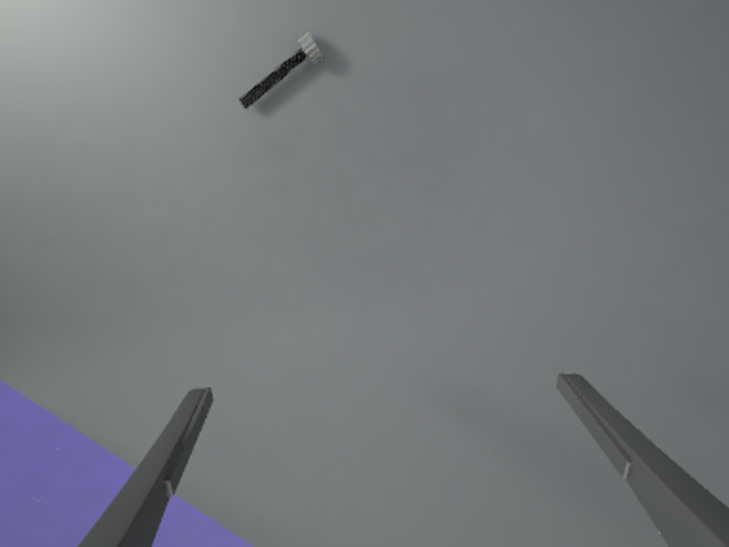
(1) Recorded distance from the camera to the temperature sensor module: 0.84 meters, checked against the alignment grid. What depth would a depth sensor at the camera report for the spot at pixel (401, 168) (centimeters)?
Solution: 19.1 cm.
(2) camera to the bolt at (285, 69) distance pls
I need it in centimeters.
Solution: 16.6 cm.
